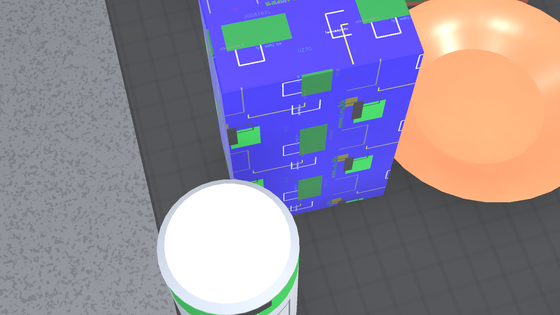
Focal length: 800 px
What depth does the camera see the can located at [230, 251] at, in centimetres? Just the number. 36.4
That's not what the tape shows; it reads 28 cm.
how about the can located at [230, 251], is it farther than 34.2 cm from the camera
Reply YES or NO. NO
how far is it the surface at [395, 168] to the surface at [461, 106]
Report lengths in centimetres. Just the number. 4.8
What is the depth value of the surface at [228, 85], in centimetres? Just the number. 26.8
